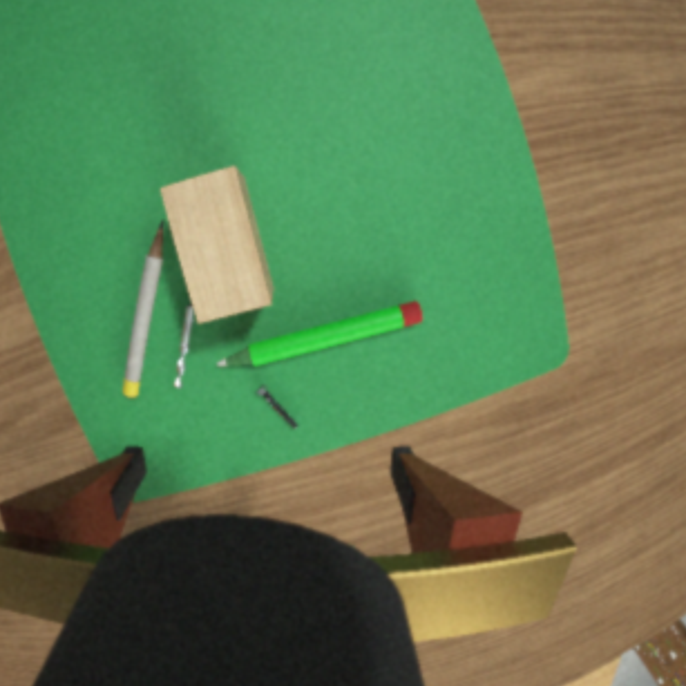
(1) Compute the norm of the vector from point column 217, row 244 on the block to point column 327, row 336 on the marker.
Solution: 9.8 centimeters.
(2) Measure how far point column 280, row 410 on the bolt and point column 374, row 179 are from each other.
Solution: 16.8 centimeters.
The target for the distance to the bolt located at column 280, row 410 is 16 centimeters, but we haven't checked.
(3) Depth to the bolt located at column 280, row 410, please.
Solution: 31.5 centimeters.
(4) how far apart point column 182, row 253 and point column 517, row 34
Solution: 28.6 centimeters.
